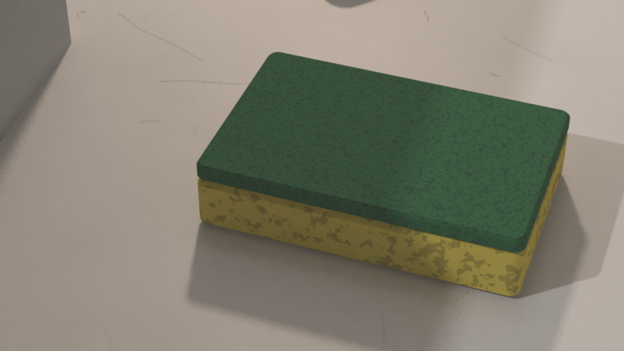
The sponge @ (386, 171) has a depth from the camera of 44.9 centimeters.
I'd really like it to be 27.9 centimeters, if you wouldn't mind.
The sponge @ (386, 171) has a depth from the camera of 44.9 centimeters.
